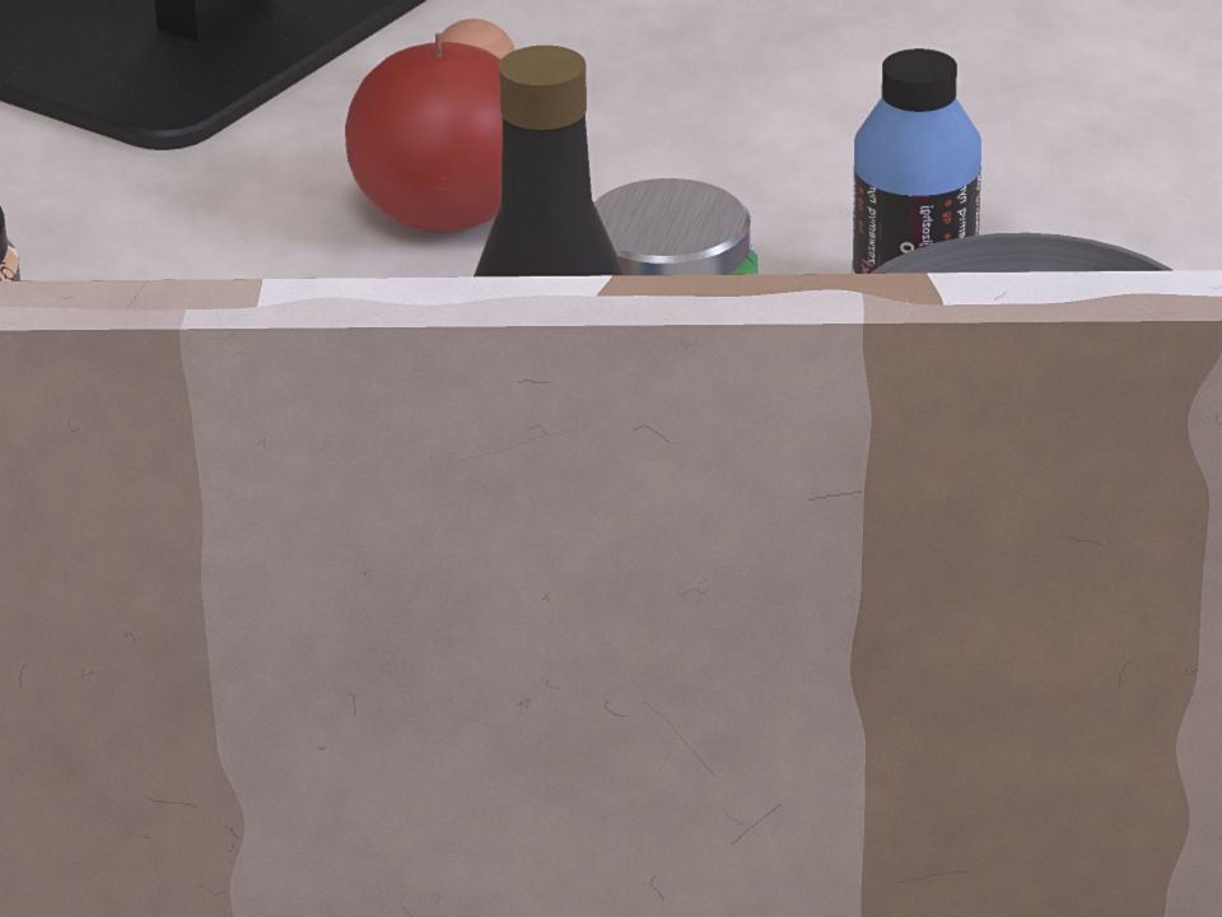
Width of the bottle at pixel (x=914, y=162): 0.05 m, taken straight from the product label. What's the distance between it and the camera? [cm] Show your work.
Real size = 5.0 cm (as stated)
Endpoints: (854, 161), (980, 161)
Size in pixels = 980 - 854 = 126 px
Focal length: about 4170 px
Depth = focal length * real size / size in pixels = 4170 * 5.0 / 126 = 165.5 cm
